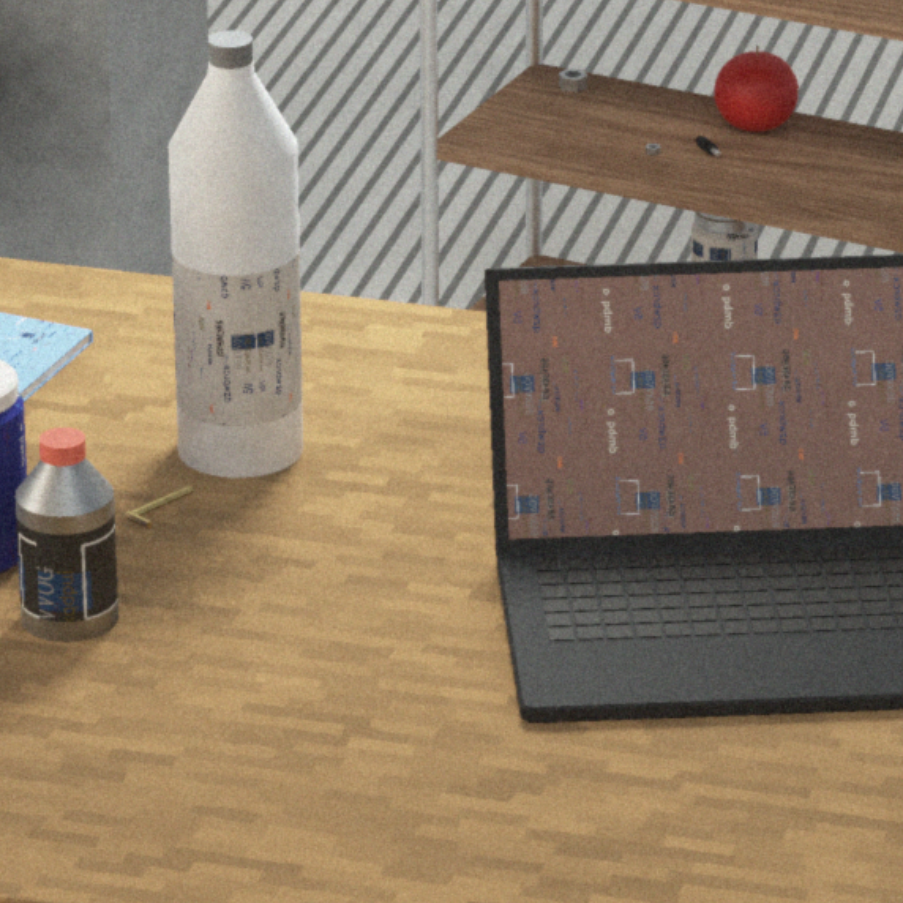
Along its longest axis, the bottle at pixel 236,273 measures 0.32 m.
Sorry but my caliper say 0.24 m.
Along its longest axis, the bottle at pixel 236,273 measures 0.24 m.
